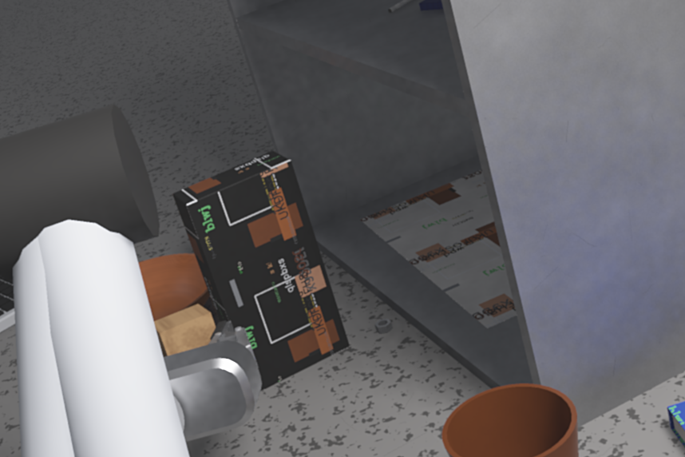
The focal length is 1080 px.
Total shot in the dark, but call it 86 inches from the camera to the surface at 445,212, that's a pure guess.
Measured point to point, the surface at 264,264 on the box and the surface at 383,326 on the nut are 5 inches apart.
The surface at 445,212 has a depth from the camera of 43 inches.
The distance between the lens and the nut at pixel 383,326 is 36 inches.
